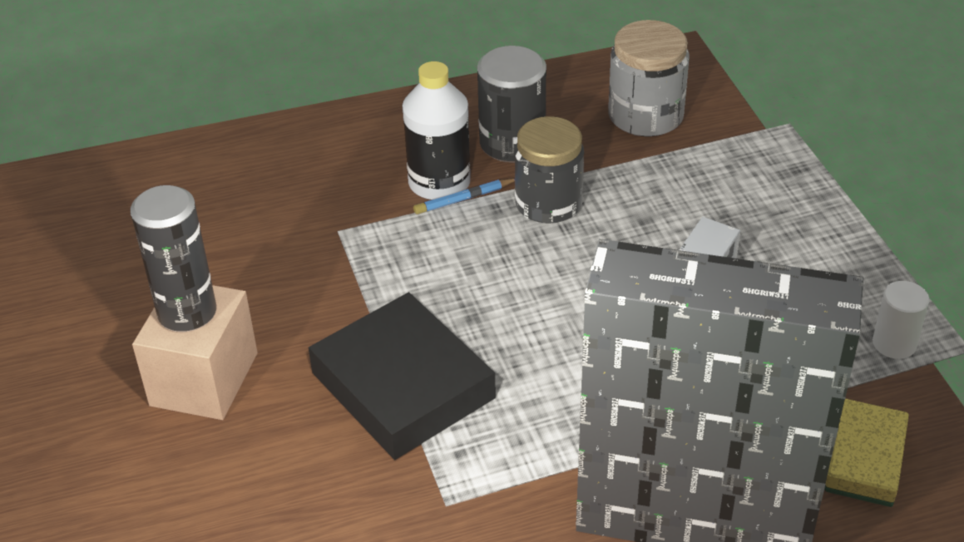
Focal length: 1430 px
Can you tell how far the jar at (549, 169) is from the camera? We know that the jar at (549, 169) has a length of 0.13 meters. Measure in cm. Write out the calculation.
Real size = 13.0 cm (given)
Endpoints: (549, 116), (549, 223)
Size in the image = 223 - 116 = 107 px
Distance = focal length × real size / size in the image = 1430 × 13.0 / 107 = 173.7 cm
